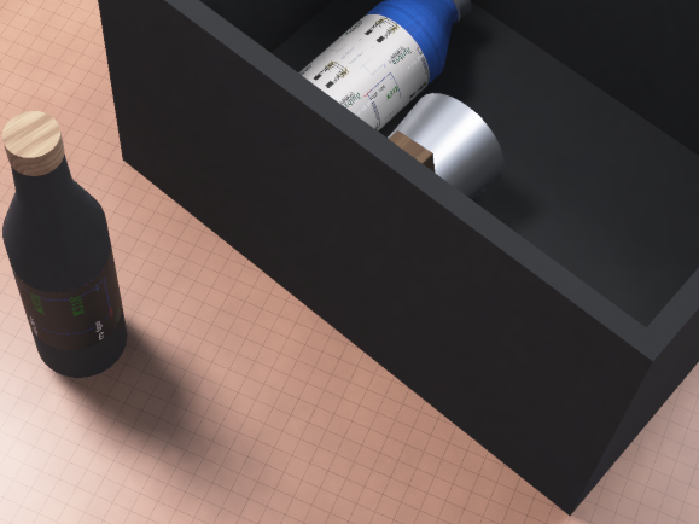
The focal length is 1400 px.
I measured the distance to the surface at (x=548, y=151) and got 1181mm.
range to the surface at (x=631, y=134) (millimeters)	1194
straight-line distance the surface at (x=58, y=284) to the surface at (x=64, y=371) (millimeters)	135
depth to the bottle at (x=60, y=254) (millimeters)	912
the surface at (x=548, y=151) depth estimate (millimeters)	1181
